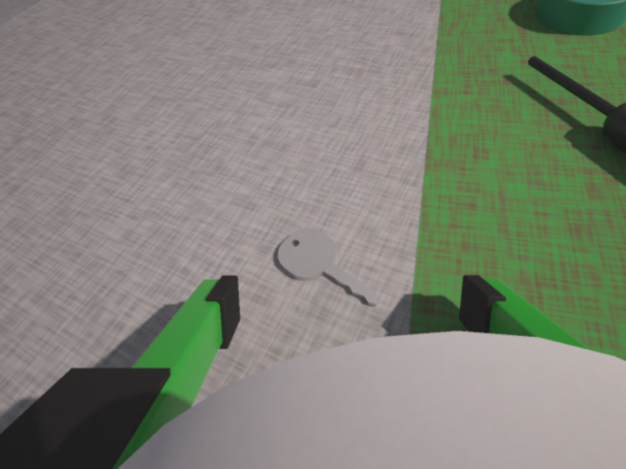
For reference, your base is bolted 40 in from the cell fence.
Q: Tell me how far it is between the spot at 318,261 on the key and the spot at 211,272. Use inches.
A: 2 in
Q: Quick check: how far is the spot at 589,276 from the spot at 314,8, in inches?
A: 11.5 in
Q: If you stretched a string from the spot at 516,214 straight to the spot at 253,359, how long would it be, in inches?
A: 5.4 in
